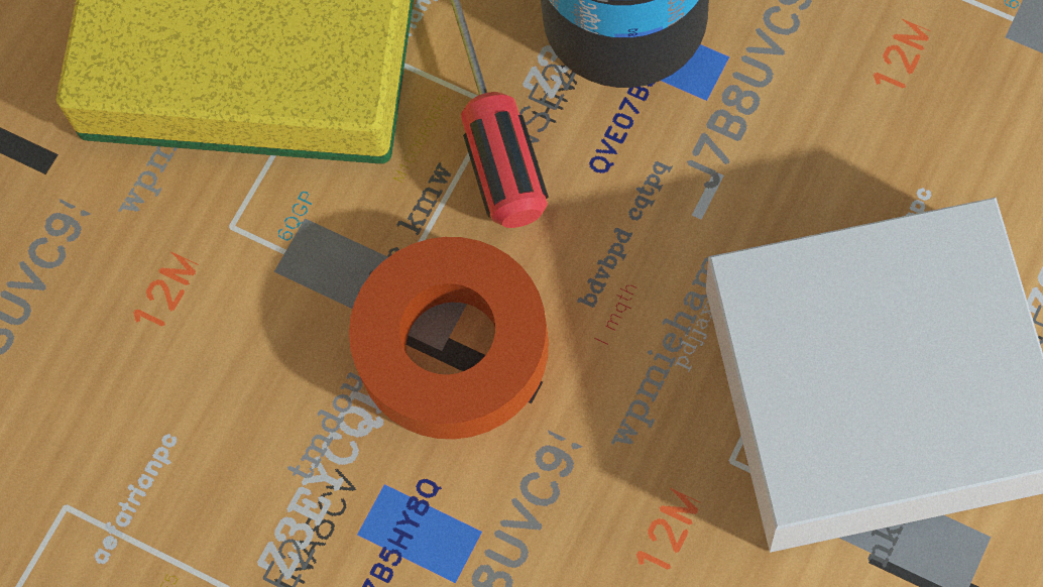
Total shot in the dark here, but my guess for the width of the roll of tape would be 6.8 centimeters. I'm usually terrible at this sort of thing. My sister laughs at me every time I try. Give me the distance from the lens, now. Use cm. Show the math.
Physical span ≈ 6.5 cm
Edges: (355, 364), (544, 311)
Apparent span = sqrt((544 - 355)^2 + (364 - 311)^2) = 196 px
Focal length ≈ 2050 px
Depth = focal length * physical span / apparent span = 2050 * 6.5 / 196 = 68.0 cm
